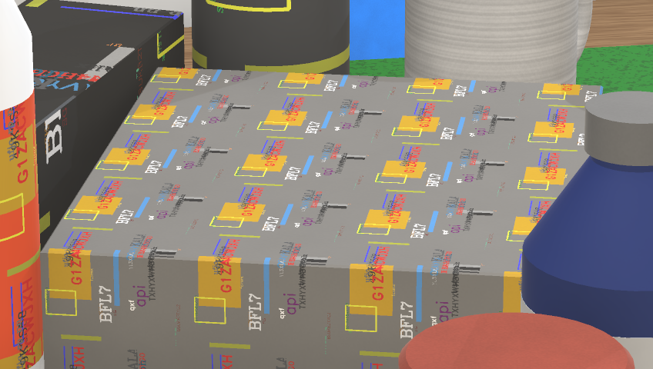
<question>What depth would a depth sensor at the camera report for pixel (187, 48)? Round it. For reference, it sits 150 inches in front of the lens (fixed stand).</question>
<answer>150 inches</answer>
